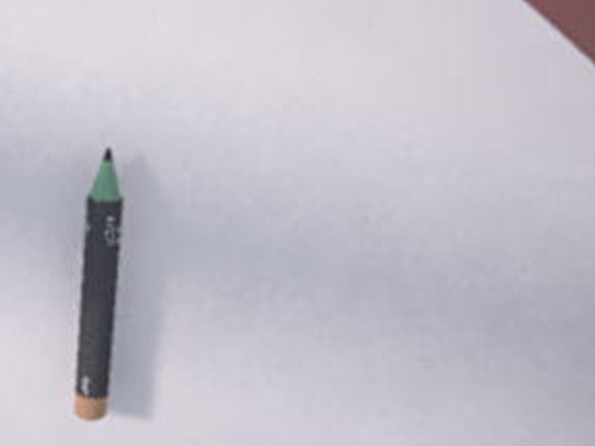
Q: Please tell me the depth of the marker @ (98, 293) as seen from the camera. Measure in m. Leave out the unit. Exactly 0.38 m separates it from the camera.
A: 0.38
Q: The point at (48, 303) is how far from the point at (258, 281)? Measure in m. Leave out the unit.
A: 0.121
